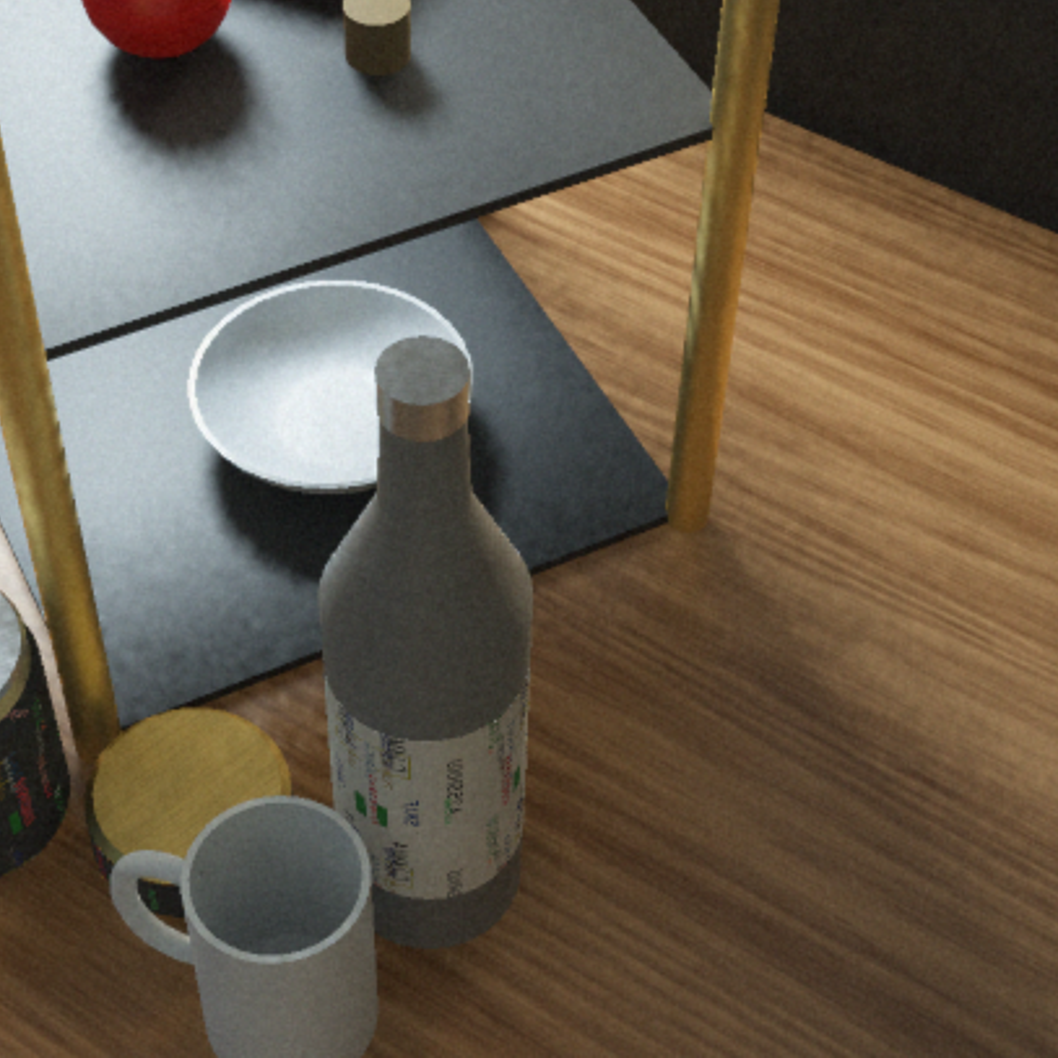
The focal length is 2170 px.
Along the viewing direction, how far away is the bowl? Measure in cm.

Somewhere near 107.7 cm.

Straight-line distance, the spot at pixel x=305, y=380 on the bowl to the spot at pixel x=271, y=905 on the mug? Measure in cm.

~30.3 cm

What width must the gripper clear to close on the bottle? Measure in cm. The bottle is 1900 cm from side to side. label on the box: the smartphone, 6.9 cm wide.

About 7.1 cm, going by the photo. Is 1900 cm a typo?

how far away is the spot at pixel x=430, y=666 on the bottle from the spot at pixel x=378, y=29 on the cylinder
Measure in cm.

Around 26.4 cm.

